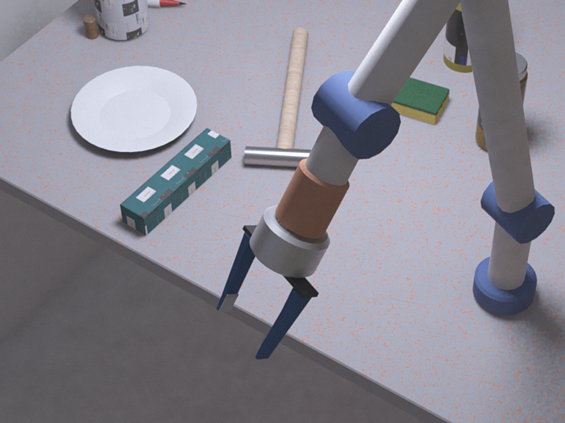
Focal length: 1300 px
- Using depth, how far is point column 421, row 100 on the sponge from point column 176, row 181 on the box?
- Looks like 0.39 m.
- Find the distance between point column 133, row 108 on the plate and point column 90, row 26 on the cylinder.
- 0.18 m
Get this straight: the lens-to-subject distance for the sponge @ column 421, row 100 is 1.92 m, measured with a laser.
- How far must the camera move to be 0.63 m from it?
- Going by the figure you gave, it's 1.29 m.
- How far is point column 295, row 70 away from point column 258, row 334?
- It comes to 0.88 m.
